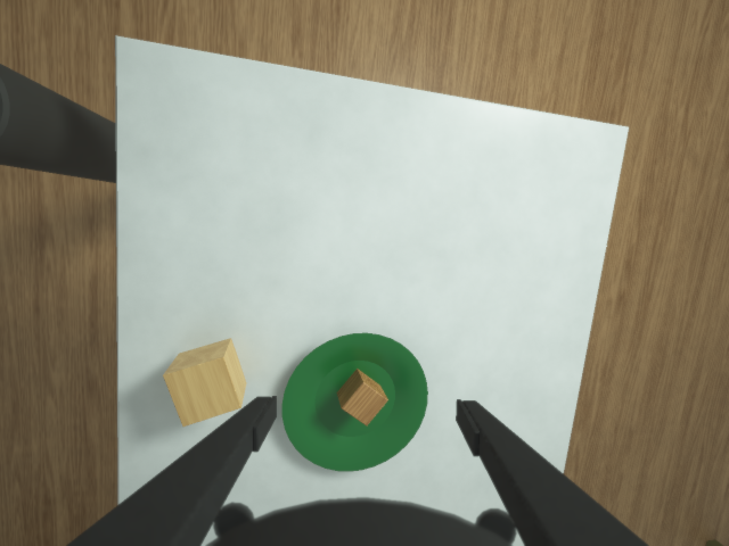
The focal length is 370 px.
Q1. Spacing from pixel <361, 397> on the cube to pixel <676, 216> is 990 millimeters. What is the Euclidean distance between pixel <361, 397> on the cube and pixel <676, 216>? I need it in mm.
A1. 990

